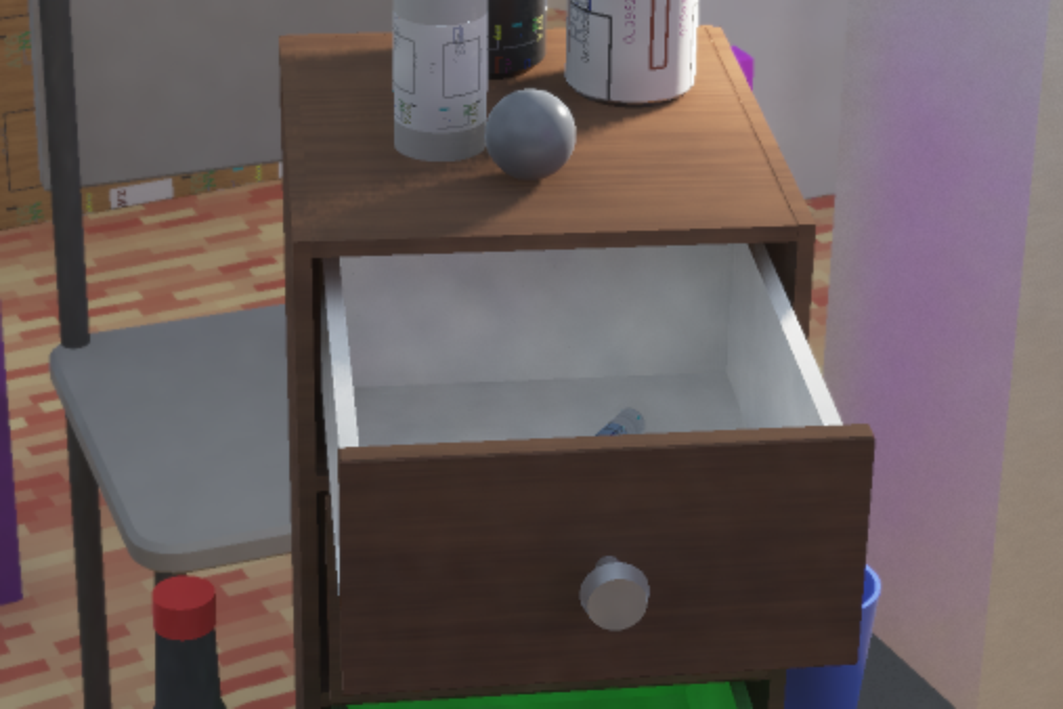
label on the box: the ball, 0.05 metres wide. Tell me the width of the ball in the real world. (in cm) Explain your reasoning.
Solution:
Actual span = 5.0 cm (from the question)
Answer: 5.0 cm
